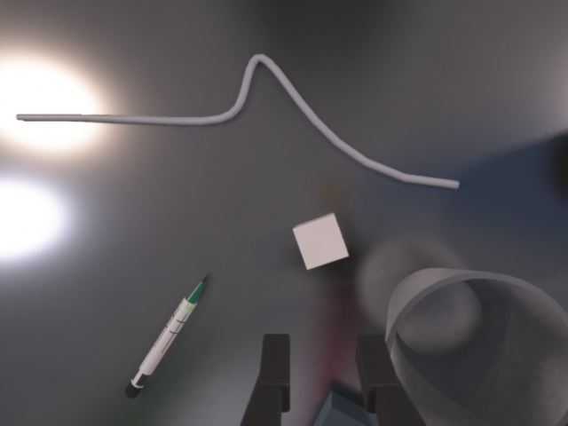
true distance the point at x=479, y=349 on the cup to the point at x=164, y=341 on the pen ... 0.21 m
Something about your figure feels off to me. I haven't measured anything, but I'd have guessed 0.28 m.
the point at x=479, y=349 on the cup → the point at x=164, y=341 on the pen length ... 0.21 m
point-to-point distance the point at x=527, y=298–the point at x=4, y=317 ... 0.35 m
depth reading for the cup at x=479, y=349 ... 0.24 m
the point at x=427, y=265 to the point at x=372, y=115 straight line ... 0.1 m
